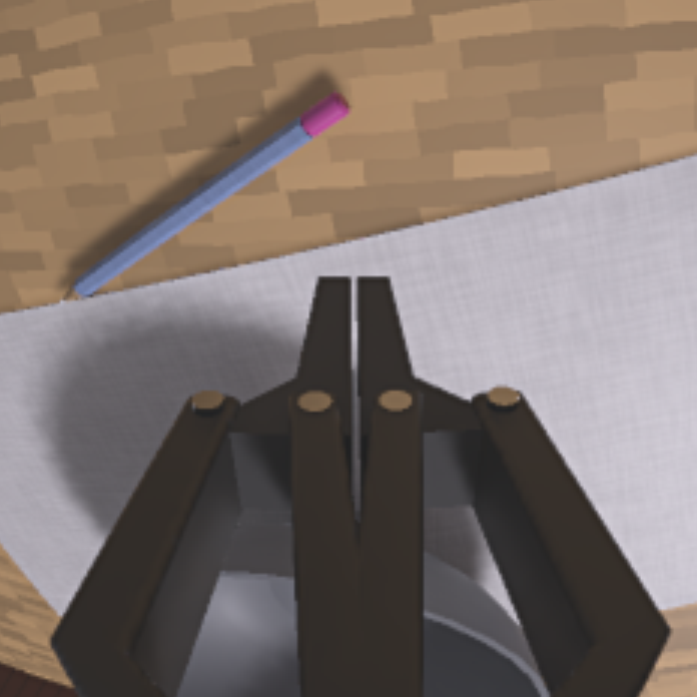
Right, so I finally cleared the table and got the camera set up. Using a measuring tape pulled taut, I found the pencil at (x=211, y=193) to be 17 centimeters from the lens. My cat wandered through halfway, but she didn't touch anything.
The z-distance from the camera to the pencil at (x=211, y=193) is 17 centimeters.
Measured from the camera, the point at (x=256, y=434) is 8 centimeters away.
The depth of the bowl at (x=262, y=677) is 27.6 centimeters.
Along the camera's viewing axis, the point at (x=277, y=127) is 16.3 centimeters out.
